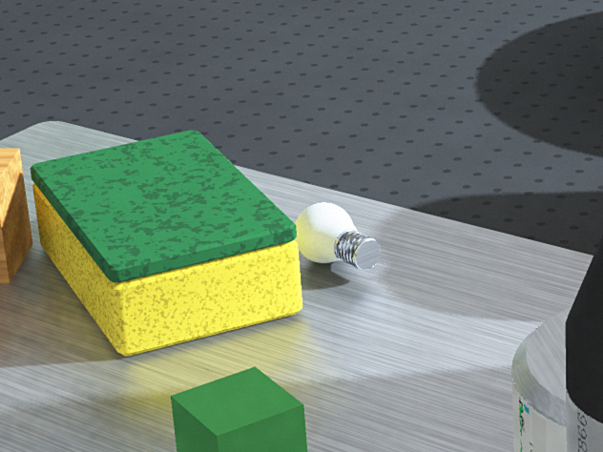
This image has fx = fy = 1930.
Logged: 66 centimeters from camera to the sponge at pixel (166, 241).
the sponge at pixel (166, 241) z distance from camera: 66 centimeters.
